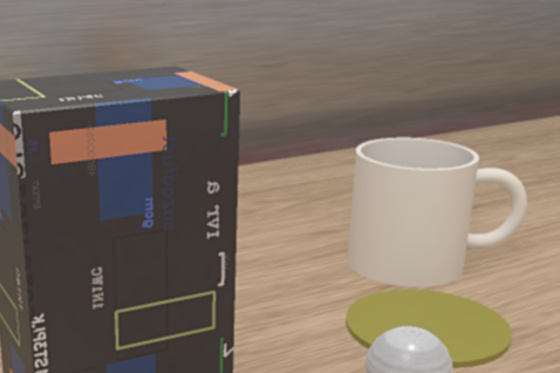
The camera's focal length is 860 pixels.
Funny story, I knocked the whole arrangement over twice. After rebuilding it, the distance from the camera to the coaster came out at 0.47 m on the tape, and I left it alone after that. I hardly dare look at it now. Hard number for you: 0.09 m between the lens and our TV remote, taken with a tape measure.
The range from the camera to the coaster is 0.47 m.
